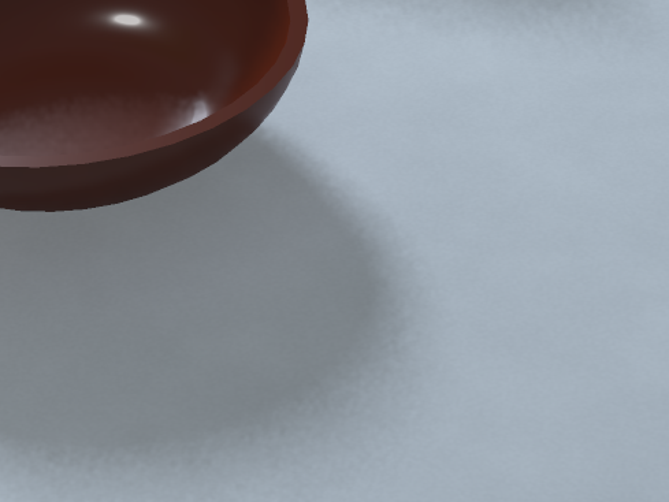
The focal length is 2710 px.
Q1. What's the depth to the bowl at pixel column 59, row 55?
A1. About 47.4 cm

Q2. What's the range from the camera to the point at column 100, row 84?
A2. About 46.6 cm

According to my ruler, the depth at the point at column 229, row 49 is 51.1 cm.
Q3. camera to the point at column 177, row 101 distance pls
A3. About 50.6 cm

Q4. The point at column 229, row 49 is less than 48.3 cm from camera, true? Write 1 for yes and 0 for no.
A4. 0

